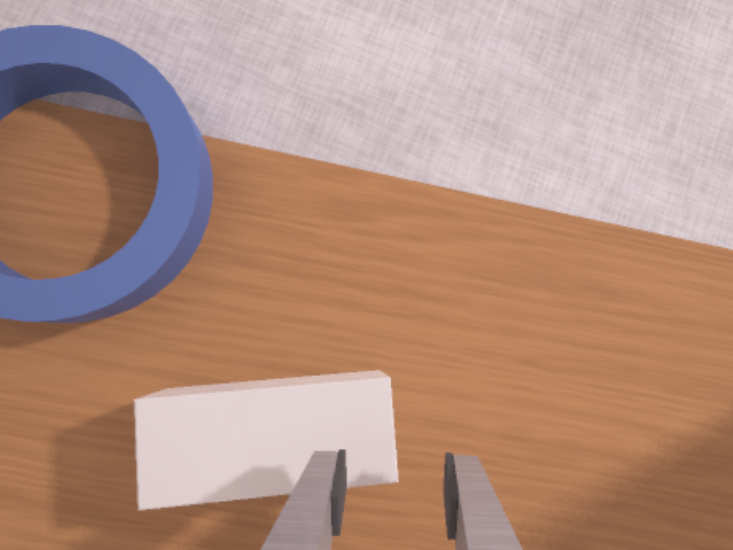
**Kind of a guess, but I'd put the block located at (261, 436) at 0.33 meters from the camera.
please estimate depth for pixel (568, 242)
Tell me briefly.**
The z-distance from the camera to pixel (568, 242) is 0.235 meters.

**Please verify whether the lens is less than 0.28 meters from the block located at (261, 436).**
Yep.

